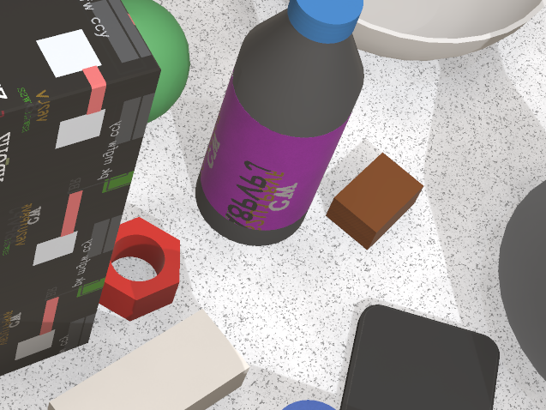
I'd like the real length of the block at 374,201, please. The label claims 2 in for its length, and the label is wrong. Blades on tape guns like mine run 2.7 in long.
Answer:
Somewhere around 1.8 in.
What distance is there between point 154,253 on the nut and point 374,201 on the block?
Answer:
Just about 4.5 in.
